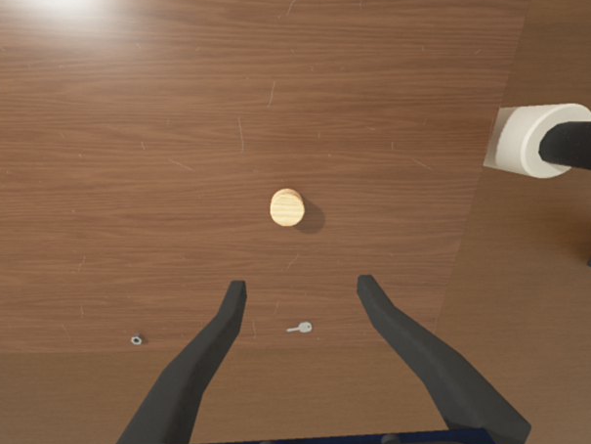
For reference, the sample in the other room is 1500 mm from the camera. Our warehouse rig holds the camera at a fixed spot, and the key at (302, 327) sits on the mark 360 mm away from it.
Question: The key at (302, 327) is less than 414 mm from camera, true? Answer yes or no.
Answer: Yes

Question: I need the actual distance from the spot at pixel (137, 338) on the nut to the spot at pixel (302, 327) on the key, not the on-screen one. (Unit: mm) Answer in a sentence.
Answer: From the spot at pixel (137, 338) on the nut to the spot at pixel (302, 327) on the key it is 242 mm.

